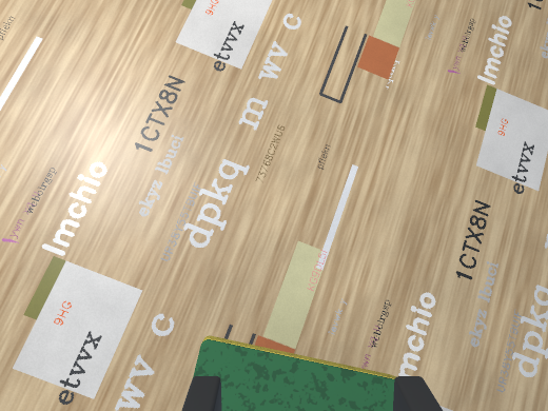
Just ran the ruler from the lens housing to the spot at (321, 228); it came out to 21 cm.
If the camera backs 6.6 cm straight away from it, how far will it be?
That would be 27.6 cm.
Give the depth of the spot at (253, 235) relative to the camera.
It's 20.5 cm away.
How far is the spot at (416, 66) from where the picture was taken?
23.9 cm from the camera.
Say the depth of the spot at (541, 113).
24.2 cm from the camera.
